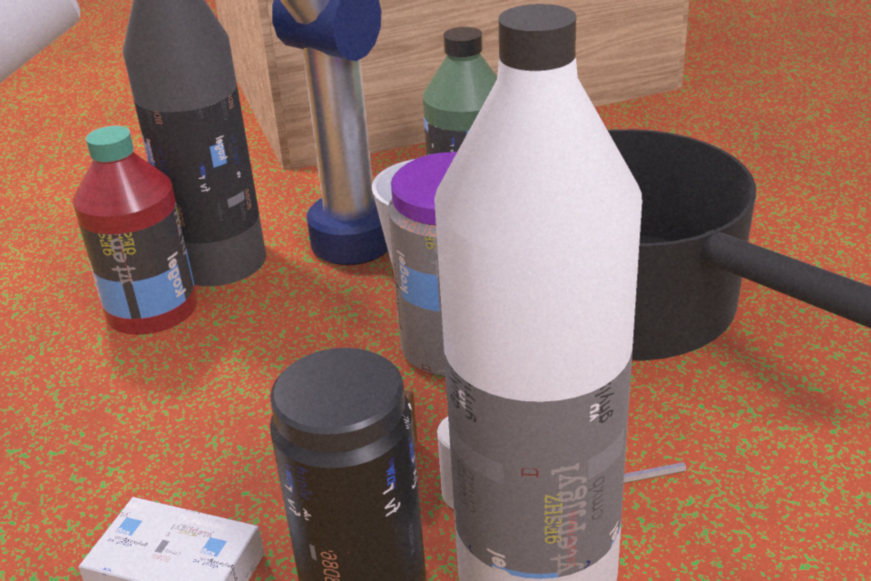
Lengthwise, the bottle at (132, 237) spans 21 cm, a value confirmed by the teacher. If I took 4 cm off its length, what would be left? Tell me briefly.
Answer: It works out to 17 cm.
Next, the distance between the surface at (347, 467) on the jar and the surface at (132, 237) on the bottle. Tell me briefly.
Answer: Straight line: 45.2 cm.
